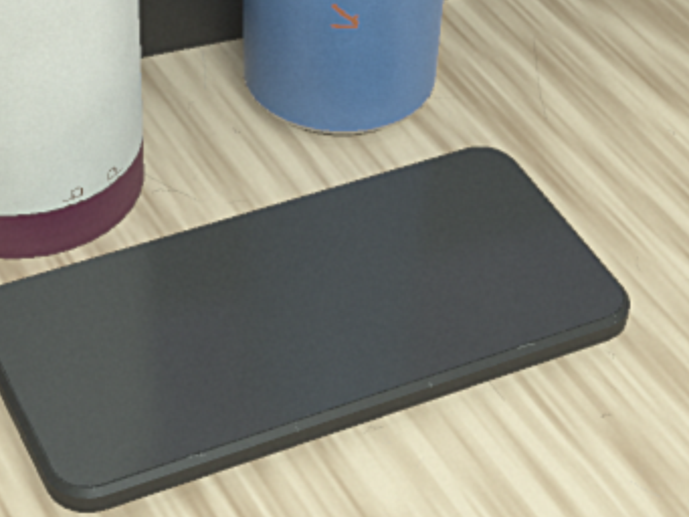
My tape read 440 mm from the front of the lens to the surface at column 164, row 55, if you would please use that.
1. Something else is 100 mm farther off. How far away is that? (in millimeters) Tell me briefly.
It works out to 540 mm.
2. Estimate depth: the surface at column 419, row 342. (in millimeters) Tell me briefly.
It's 366 mm away.
